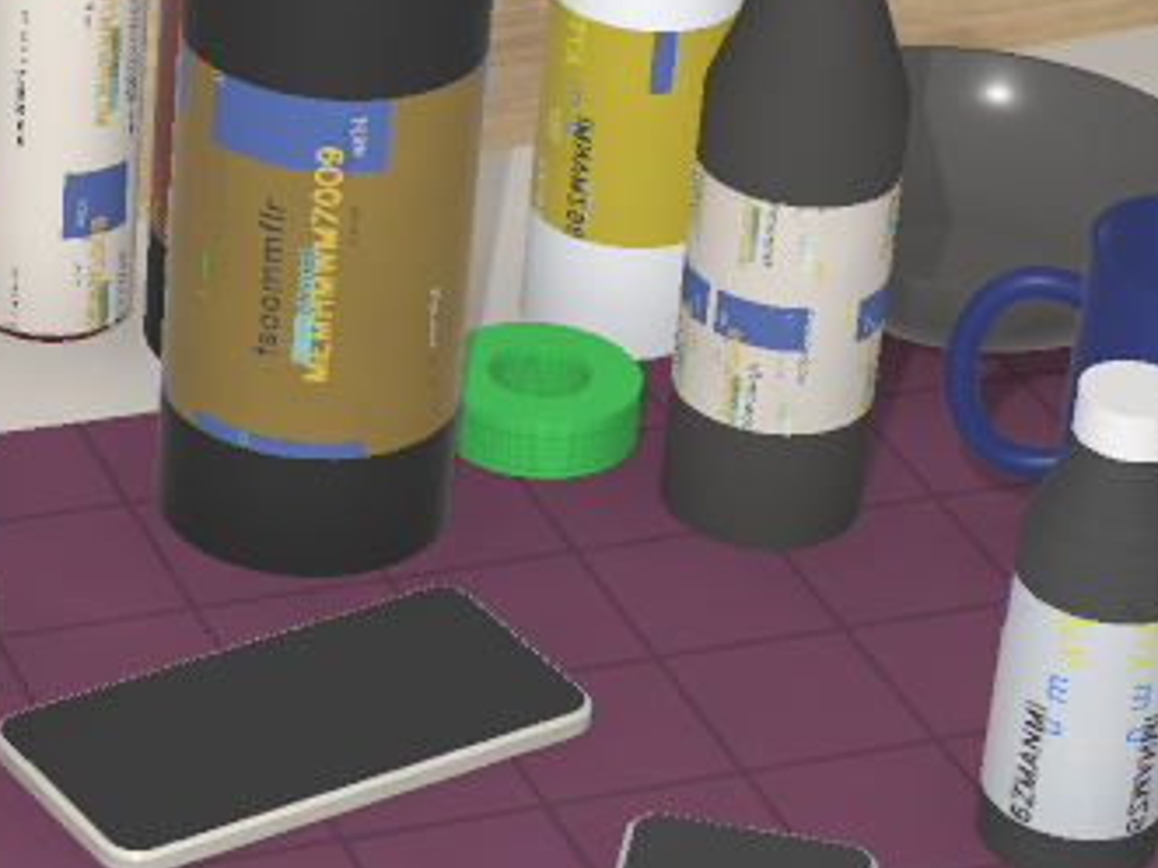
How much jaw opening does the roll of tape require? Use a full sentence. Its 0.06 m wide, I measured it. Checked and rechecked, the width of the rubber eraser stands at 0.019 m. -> The true width of the roll of tape is 0.06 m.
